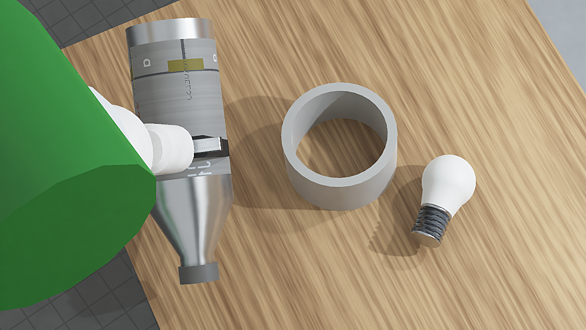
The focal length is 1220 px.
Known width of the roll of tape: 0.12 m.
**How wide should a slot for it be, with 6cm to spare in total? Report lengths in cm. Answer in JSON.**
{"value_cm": 18}

